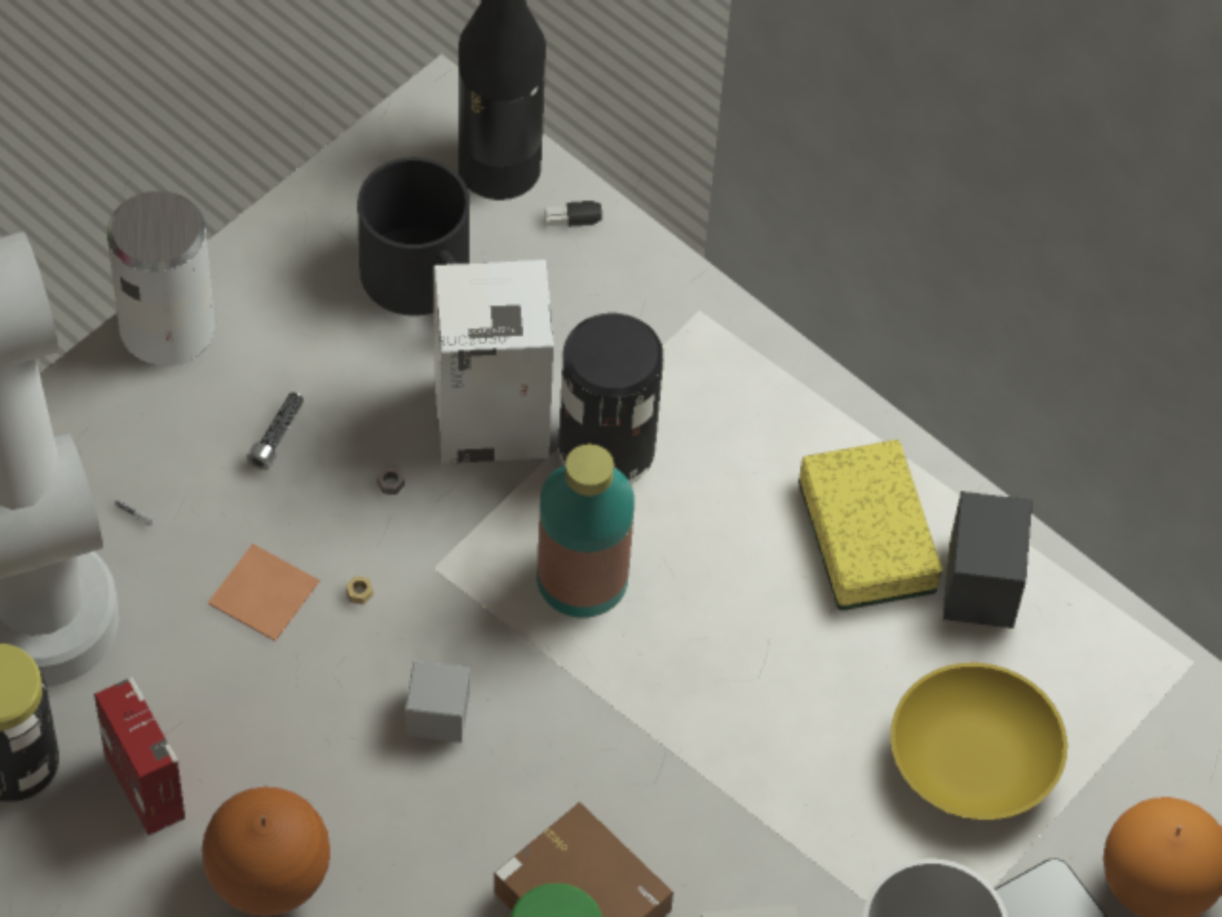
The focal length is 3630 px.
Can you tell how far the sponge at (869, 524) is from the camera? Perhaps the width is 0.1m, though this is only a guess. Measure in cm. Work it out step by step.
True span ≈ 7.2 cm
Edges: (818, 540), (920, 508)
Span in the image = sqrt((920 - 818)^2 + (540 - 508)^2) = 107 px
Distance from the camera = focal length * true span / span in the image = 3630 * 7.2 / 107 = 244.3 cm
